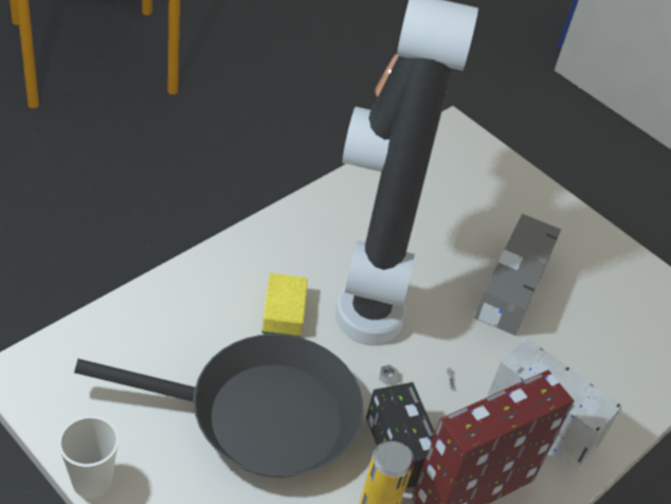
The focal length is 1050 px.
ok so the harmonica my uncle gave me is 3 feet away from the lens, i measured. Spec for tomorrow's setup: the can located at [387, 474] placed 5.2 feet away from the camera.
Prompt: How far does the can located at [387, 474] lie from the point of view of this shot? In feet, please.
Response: approx. 4.3 feet

